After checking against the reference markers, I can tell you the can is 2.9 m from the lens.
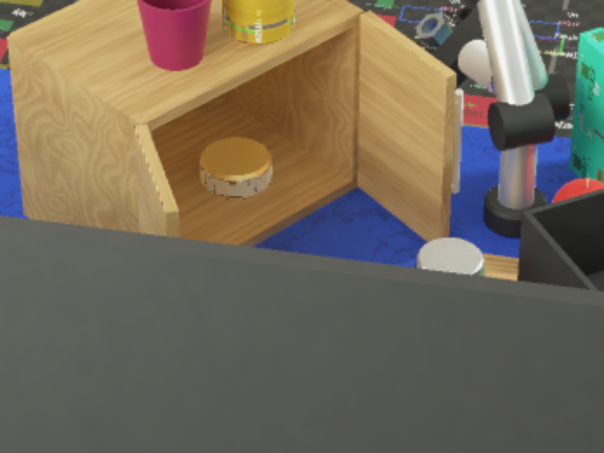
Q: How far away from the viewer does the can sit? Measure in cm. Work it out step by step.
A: Depth ≈ 290.0 cm (from the question)
Answer: 290.0 cm
